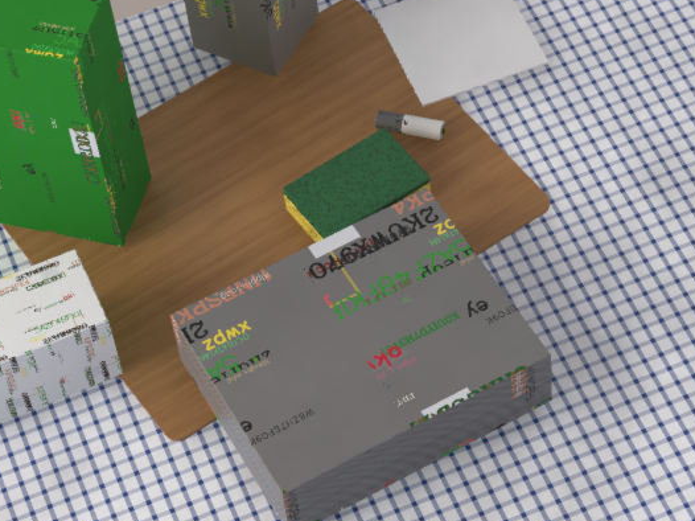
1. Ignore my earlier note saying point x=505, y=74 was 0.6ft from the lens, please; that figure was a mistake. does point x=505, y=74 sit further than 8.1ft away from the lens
No.
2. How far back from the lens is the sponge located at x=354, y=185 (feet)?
5.7
